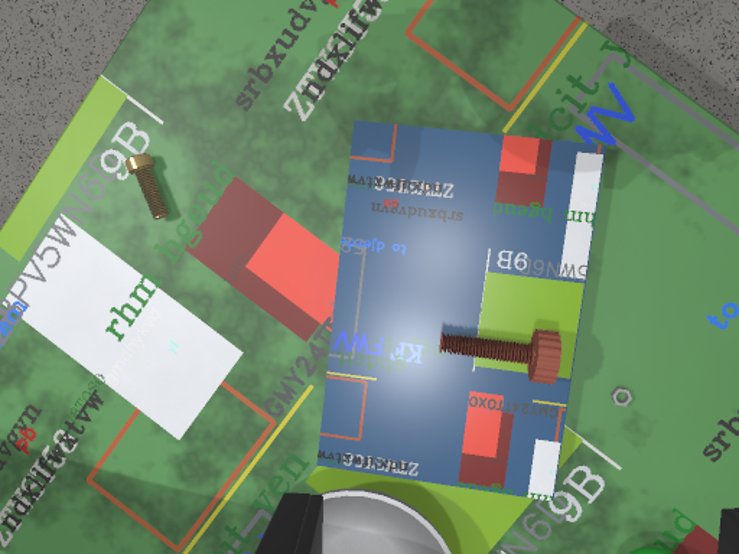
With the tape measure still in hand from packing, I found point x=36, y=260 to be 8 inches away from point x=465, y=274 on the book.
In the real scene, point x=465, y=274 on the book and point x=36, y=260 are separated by 8 inches, point to point.
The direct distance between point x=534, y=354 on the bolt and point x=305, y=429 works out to 4 inches.
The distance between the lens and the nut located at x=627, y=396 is 11 inches.
